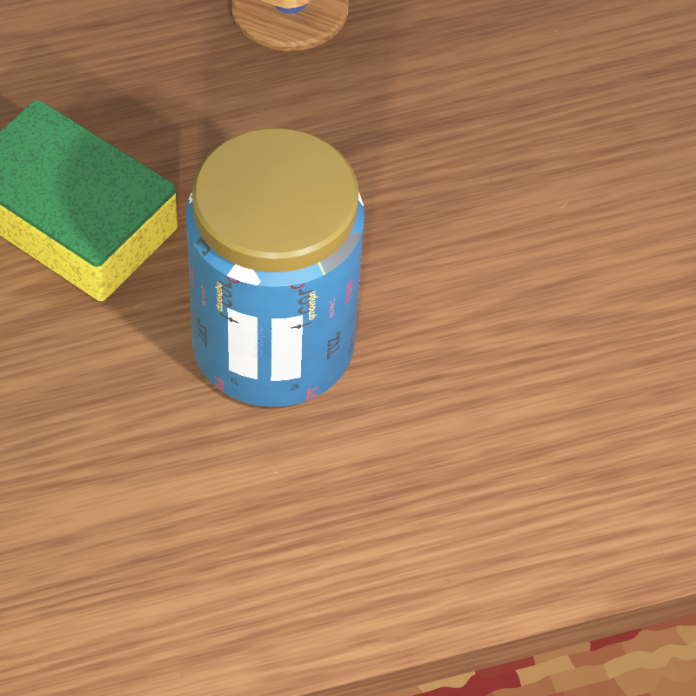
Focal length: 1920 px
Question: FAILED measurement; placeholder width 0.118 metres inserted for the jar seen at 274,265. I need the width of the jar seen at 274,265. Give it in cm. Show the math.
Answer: Depth ≈ 95.6 cm
Edge pixels: (189, 267), (359, 267)
Apparent size = 359 - 189 = 170 px
True size = depth × apparent size / focal length = 95.6 × 170 / 1920 = 8.5 cm
